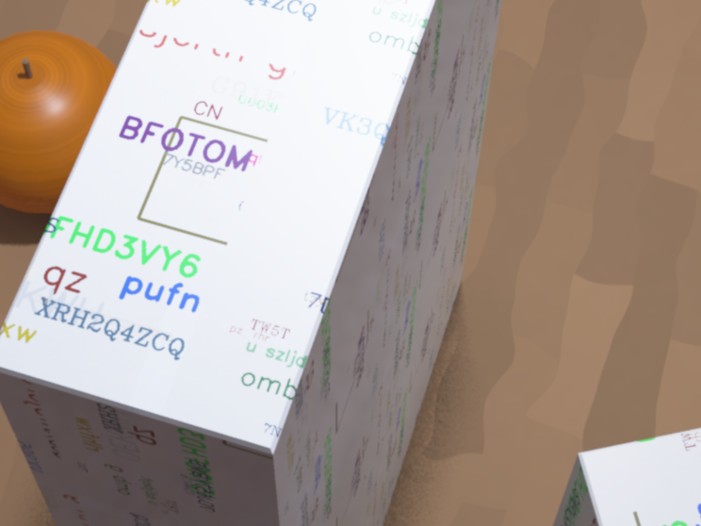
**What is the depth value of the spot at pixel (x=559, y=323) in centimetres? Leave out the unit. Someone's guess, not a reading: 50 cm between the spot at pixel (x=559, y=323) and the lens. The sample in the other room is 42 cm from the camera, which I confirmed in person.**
67.6

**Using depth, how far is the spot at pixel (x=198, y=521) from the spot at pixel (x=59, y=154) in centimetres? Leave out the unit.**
30

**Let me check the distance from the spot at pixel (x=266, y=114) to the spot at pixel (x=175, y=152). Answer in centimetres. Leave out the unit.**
2

